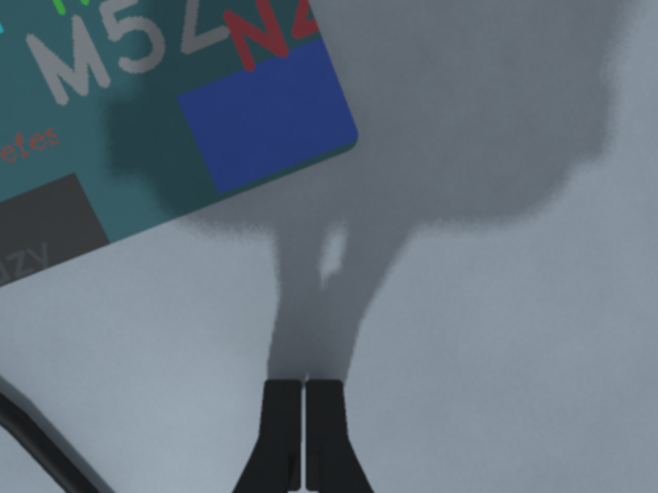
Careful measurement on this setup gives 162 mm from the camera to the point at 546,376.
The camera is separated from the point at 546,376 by 162 mm.
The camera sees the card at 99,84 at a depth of 135 mm.
